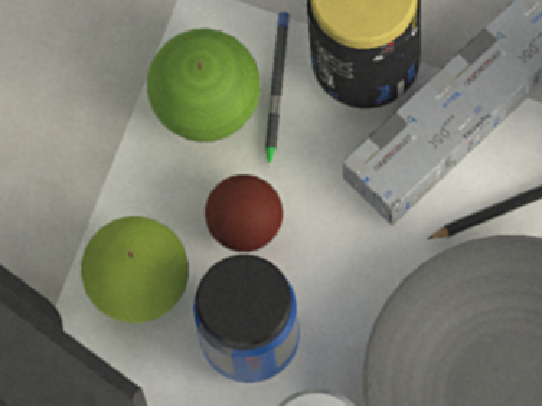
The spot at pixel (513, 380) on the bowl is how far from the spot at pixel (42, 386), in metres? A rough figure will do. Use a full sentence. Measured point to point, the spot at pixel (513, 380) on the bowl and the spot at pixel (42, 386) are 0.4 m apart.
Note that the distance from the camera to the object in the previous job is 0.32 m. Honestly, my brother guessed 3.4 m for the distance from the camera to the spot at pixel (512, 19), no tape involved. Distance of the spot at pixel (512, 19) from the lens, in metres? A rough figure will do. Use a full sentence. The scene depth at the spot at pixel (512, 19) is 2.3 m.
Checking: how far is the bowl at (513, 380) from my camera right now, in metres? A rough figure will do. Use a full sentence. The distance from the camera to the bowl at (513, 380) is 2.2 m.
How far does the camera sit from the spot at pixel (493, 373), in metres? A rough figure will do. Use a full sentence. The depth of the spot at pixel (493, 373) is 2.2 m.
